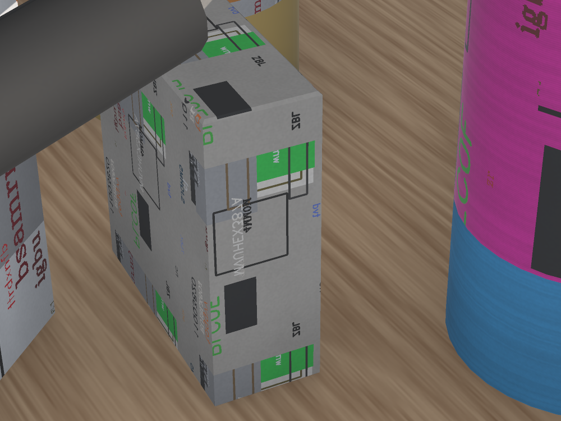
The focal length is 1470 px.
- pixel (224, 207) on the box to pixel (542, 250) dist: 74 mm
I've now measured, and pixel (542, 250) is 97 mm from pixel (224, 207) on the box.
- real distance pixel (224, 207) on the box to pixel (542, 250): 97 mm
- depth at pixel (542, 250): 442 mm
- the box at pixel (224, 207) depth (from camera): 435 mm
